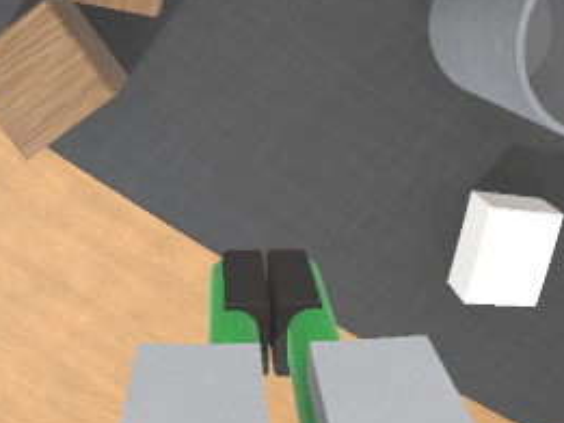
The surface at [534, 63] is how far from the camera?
29.4 cm
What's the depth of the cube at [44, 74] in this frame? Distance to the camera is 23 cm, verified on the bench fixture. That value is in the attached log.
23 cm
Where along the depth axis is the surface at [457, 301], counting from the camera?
33.9 cm
